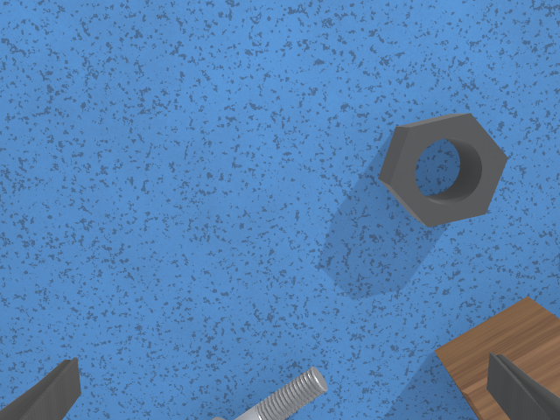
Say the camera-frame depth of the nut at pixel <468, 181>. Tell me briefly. Its depth is about 145 mm.
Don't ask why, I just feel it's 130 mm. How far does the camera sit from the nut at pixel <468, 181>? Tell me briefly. About 145 mm.
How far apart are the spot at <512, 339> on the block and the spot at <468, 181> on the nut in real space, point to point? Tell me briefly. Looks like 55 mm.
